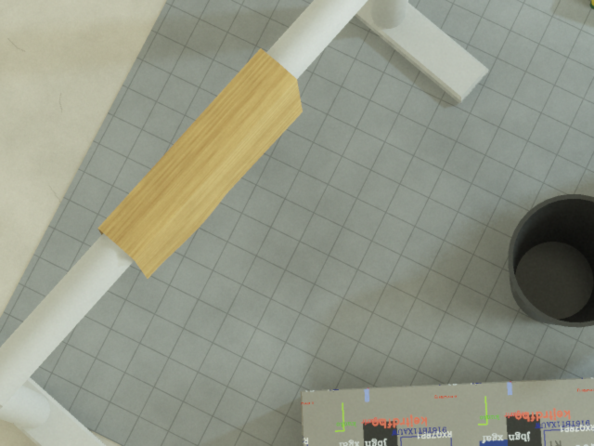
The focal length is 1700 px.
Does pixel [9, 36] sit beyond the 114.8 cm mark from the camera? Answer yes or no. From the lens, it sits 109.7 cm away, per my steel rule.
No.
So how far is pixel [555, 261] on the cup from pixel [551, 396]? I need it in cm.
I get 10 cm.
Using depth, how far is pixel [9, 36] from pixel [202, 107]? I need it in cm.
I get 13.4 cm.
